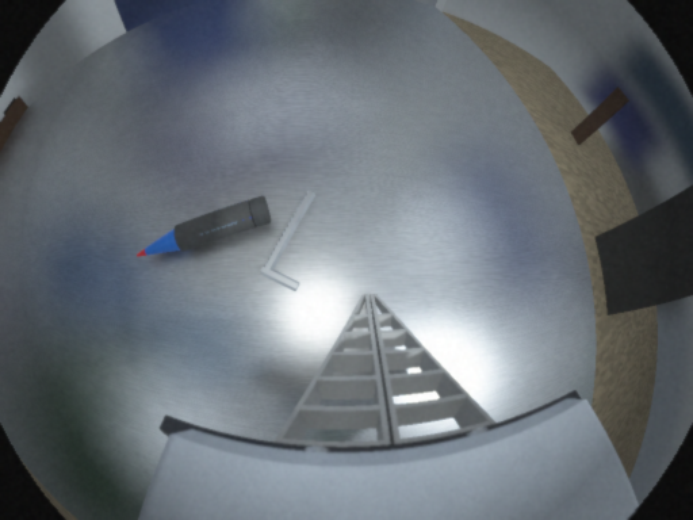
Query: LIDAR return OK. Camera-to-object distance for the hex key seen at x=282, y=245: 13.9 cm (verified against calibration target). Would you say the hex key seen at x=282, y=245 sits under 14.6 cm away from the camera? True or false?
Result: True
